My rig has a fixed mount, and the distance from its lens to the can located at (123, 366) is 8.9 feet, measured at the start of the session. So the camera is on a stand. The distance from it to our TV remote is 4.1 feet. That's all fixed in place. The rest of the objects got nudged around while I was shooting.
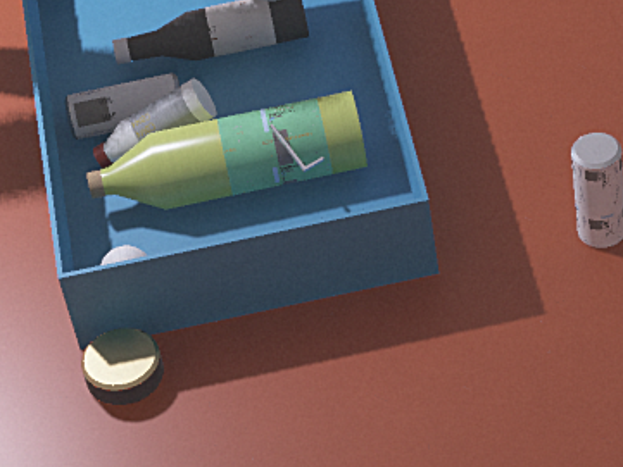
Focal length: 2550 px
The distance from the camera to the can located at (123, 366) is 8.9 feet.
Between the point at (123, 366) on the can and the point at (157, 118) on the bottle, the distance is 1.1 feet.
